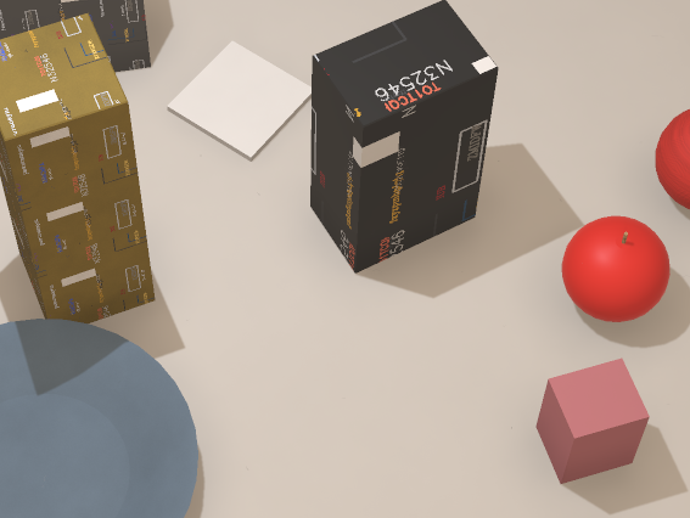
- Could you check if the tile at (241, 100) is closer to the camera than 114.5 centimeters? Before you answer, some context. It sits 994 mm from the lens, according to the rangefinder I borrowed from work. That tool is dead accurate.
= yes
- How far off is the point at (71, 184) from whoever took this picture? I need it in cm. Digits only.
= 81
